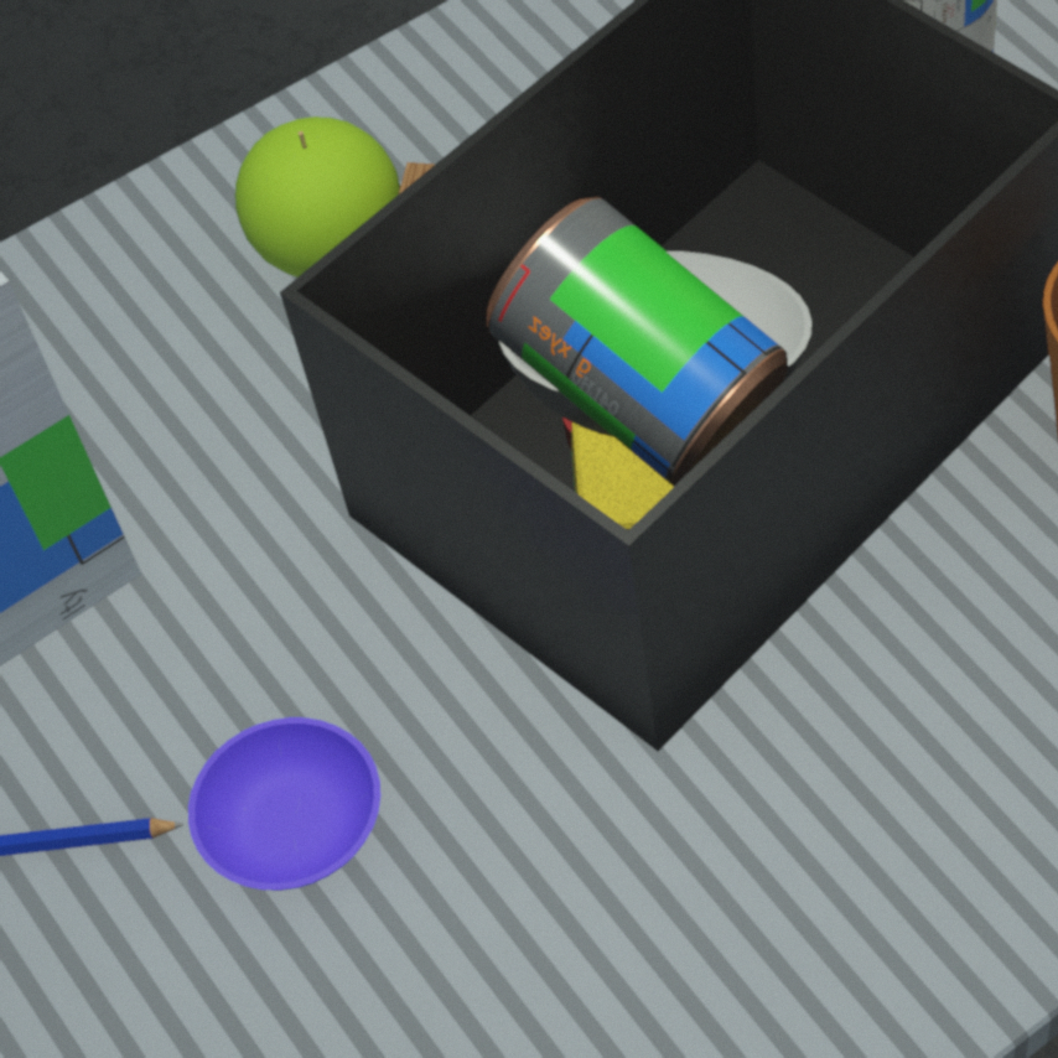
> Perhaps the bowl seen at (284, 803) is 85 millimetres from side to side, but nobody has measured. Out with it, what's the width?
approx. 83 millimetres
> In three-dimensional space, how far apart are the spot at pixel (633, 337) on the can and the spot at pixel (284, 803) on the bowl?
approx. 272 millimetres
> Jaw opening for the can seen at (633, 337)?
approx. 73 millimetres
